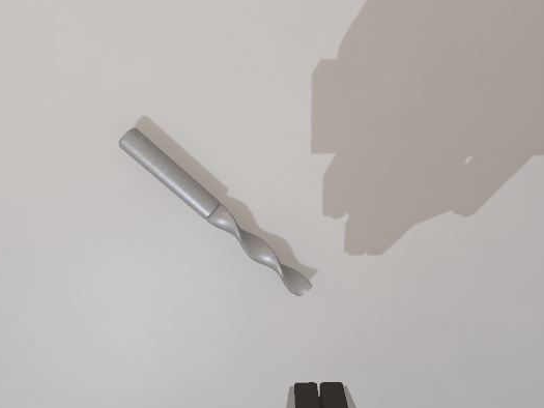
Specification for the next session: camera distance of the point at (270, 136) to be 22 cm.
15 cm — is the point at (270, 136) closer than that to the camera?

yes

